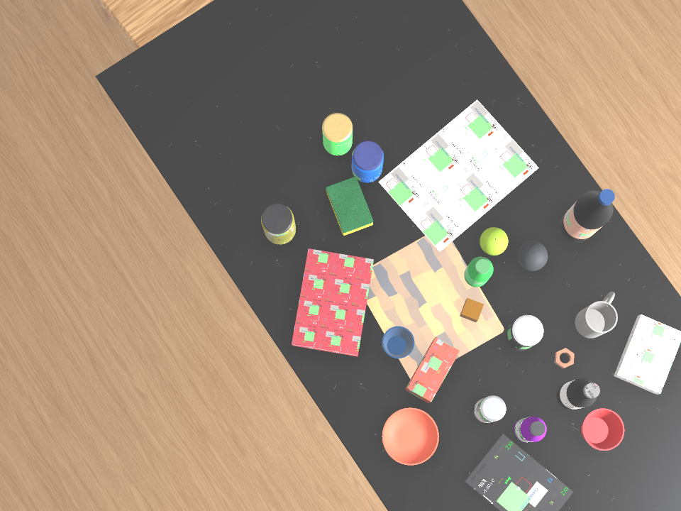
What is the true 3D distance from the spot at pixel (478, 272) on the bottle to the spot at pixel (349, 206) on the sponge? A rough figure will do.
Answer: 0.3 m
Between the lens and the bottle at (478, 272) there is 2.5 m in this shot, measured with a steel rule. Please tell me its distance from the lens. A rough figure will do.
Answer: 2.5 m
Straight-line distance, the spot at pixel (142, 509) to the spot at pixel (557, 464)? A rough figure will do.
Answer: 1.2 m
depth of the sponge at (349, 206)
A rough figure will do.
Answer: 2.6 m
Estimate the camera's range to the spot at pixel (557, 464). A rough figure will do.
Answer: 2.6 m
